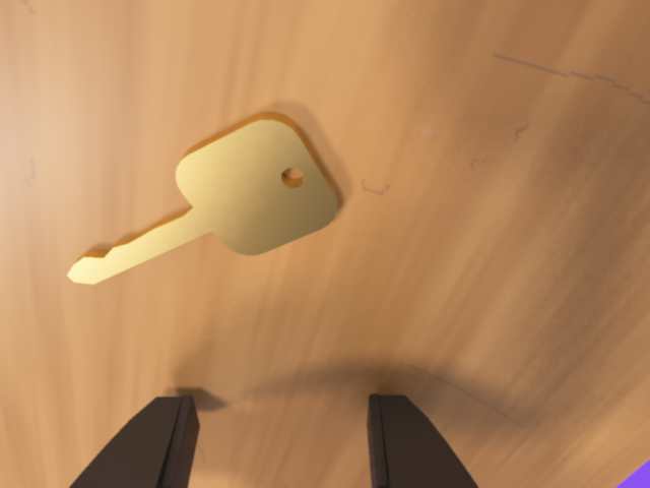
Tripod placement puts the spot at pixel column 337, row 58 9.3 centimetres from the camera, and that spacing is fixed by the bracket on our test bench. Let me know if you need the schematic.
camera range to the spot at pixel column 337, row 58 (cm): 9.3
